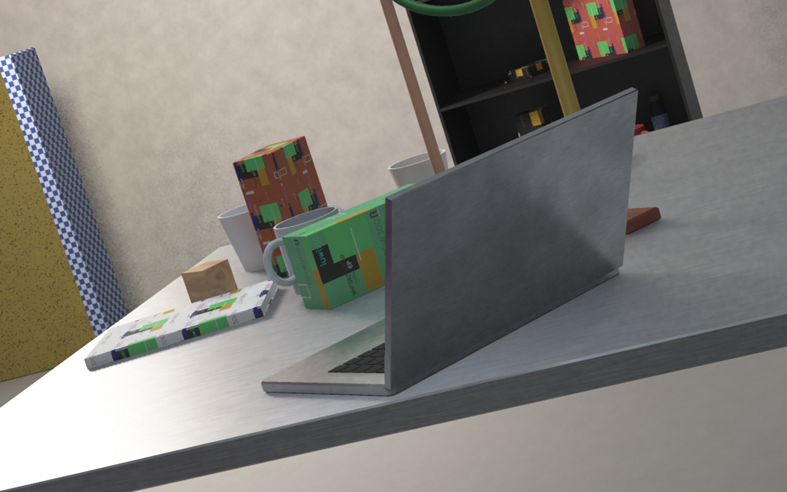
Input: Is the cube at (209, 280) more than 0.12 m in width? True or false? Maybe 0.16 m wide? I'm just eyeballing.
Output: False
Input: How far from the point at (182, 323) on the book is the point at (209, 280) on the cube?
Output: Close to 0.15 m.
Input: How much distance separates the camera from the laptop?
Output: About 1.55 m.
